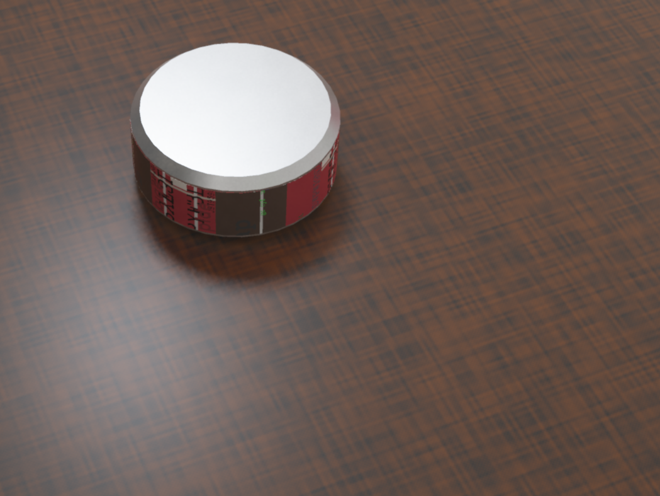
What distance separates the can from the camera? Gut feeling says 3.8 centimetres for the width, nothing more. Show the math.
Actual size: about 8.2 cm
Endpoints: (131, 139), (338, 139)
Size in pixels = 338 - 131 = 207 px
Focal length: about 1570 px
Depth = focal length * actual size / size in pixels = 1570 * 8.2 / 207 = 62.2 cm
